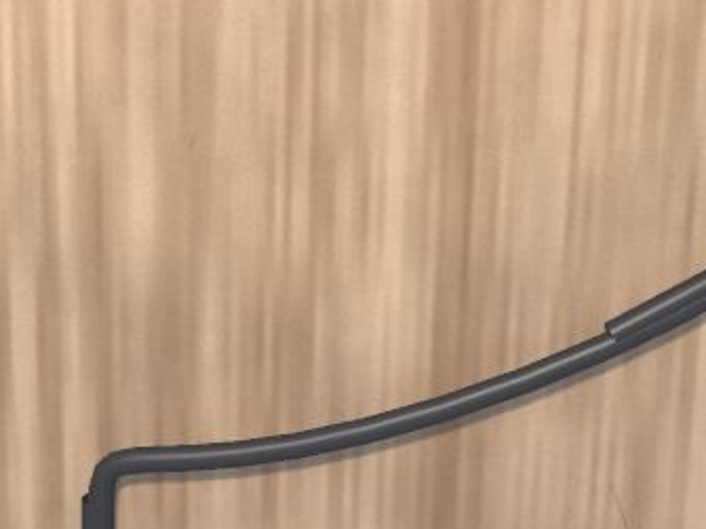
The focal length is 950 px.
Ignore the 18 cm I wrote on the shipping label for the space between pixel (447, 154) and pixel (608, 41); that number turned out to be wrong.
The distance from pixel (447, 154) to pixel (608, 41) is 4.4 cm.
